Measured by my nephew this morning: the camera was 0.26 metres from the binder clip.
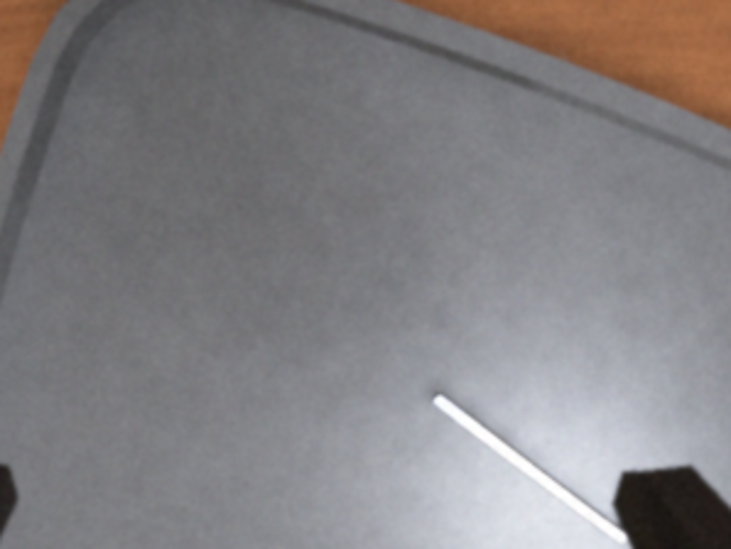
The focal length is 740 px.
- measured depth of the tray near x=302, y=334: 0.182 metres
